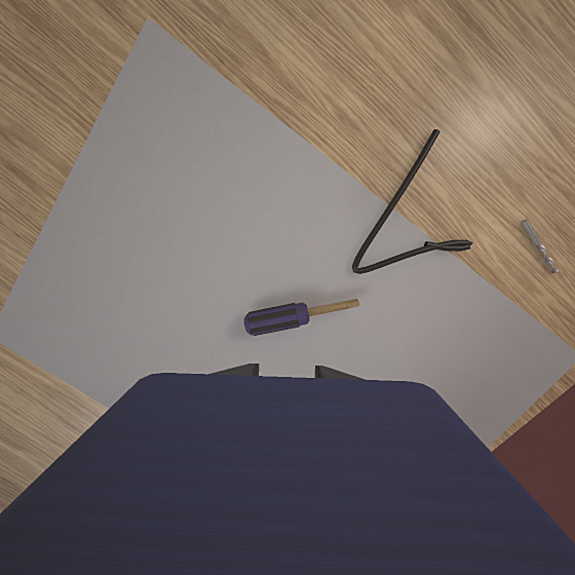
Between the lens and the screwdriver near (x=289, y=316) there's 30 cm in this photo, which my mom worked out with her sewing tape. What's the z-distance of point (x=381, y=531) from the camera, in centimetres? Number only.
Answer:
5.3
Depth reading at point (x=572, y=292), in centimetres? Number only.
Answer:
31.6
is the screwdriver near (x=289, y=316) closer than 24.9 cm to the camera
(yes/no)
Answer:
No.
